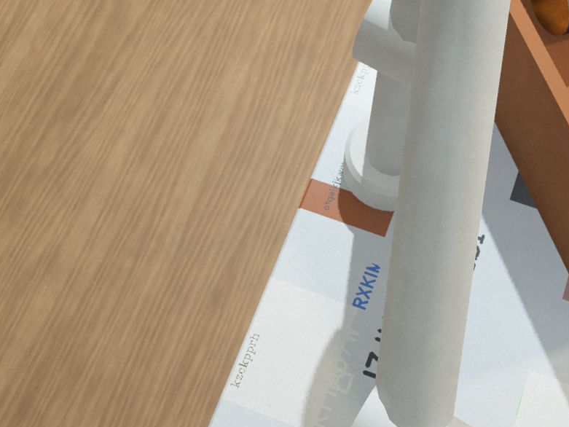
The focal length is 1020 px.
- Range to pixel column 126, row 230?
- 1.62 m.
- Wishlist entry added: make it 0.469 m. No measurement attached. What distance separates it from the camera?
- 1.62 m.
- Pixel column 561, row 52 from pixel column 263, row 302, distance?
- 0.339 m.
